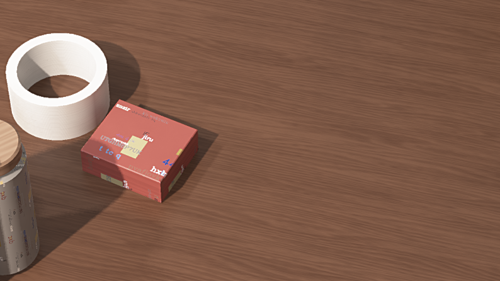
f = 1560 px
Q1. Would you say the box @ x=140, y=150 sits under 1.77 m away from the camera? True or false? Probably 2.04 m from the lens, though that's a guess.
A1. true

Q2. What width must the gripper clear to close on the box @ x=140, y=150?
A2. ~0.09 m

